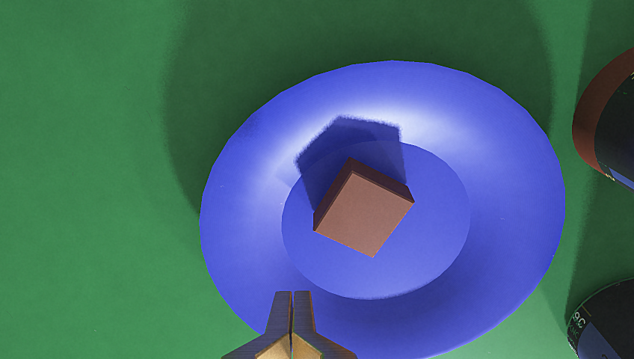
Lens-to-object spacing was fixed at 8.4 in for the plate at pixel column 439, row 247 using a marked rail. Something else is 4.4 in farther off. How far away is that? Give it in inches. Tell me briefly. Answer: That would be 12.8 in.
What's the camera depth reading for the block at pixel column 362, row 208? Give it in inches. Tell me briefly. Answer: That's 7.1 in.
